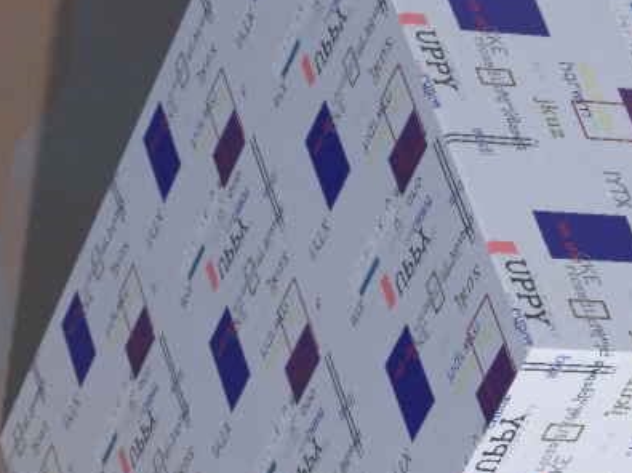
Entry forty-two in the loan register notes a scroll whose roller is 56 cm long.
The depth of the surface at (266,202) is 87.6 cm.
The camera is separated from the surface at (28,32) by 111.6 cm.
